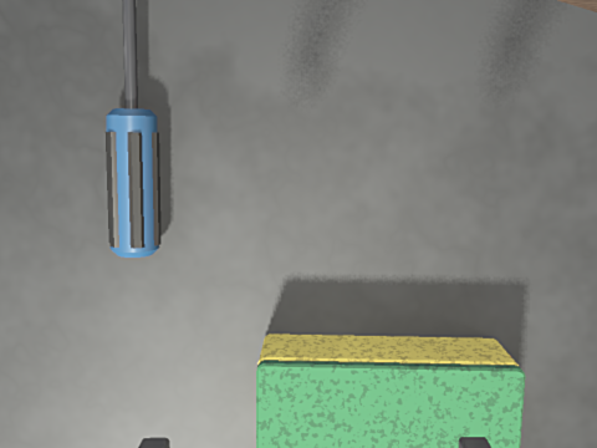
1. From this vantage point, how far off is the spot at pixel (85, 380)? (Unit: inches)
approx. 11.7 in
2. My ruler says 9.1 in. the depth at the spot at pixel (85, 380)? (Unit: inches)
9.1 in
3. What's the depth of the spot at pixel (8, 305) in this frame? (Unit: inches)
approx. 8.9 in
